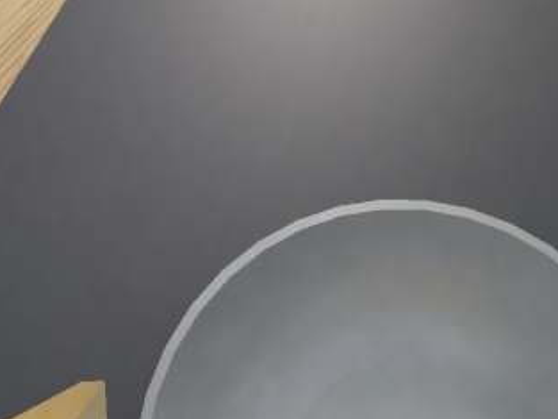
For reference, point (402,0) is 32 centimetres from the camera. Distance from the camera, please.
32 centimetres
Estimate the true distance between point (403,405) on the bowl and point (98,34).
Around 18 centimetres
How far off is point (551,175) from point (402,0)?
Around 9.2 centimetres
